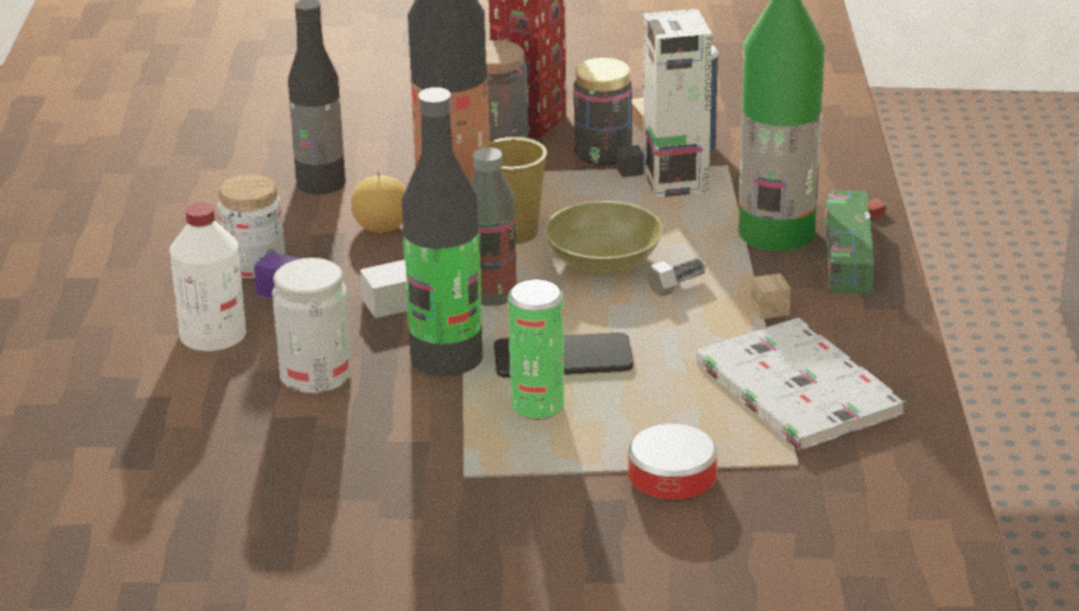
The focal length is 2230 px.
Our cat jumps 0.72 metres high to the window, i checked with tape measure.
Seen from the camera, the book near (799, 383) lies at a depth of 2.24 metres.
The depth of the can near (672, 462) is 2.09 metres.
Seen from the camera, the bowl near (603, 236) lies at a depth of 2.52 metres.
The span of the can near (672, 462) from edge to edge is 0.08 metres.
